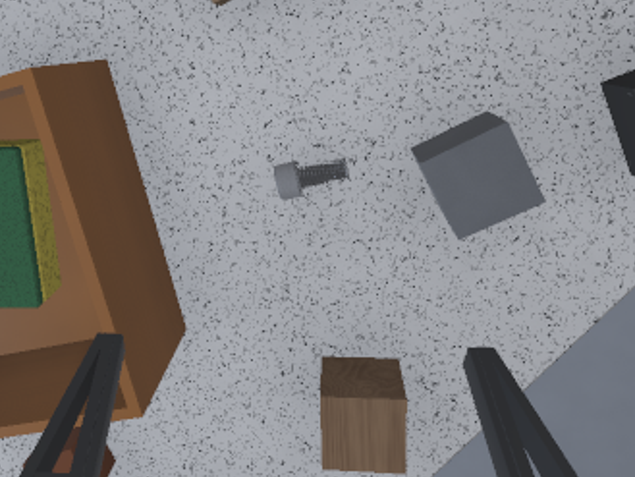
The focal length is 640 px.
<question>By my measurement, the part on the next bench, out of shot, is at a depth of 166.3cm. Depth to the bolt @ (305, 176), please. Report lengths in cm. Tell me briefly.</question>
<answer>Looks like 32.4 centimetres.</answer>
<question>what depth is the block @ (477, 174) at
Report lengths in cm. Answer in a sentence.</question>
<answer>The camera is 29.5 centimetres from the block @ (477, 174).</answer>
